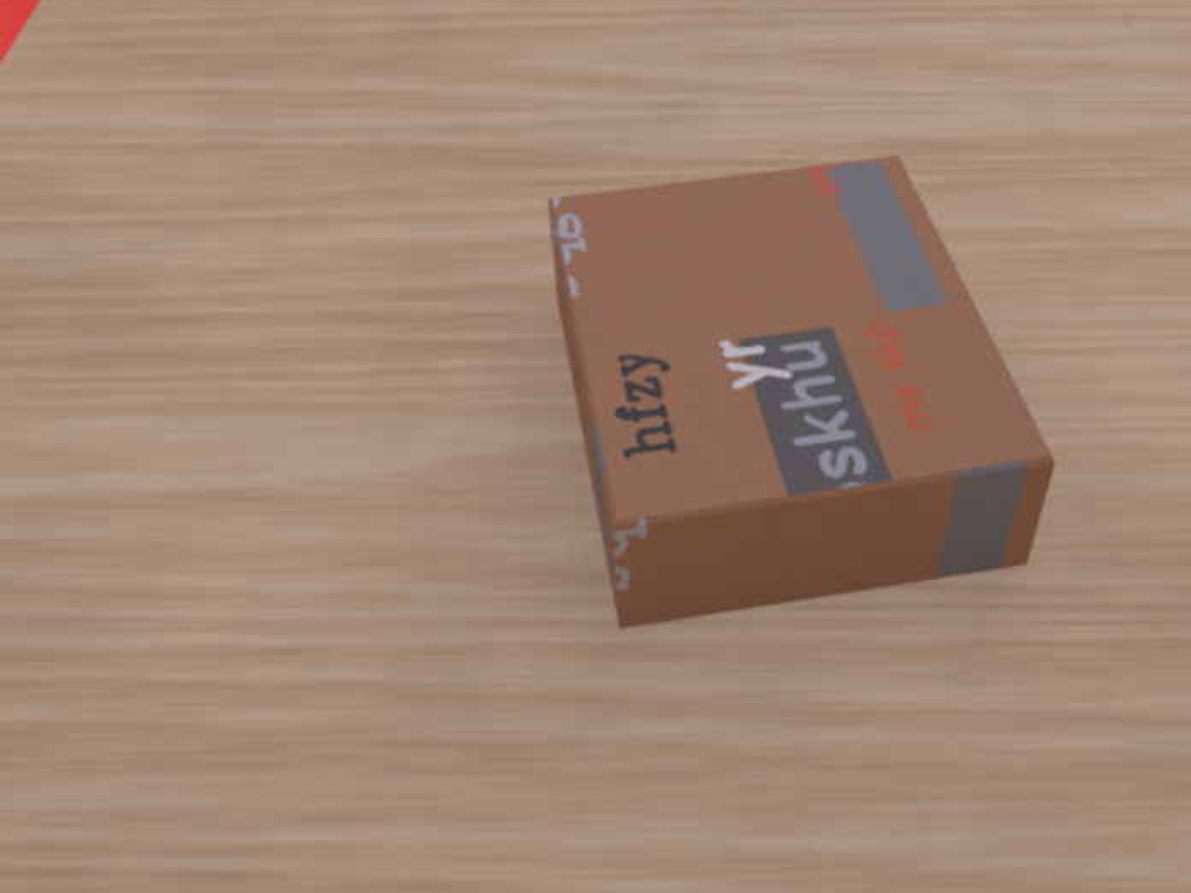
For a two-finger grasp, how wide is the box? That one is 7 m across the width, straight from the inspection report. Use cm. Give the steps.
7 m can't be right, so I'll go by the picture.
Depth ≈ 24.1 cm
Edge pixels: (579, 414), (996, 348)
Apparent span = √((996 - 579)² + (414 - 348)²) = 422 px
Focal length ≈ 1380 px
Physical span = depth × apparent span / focal length = 24.1 × 422 / 1380 = 7.4 cm
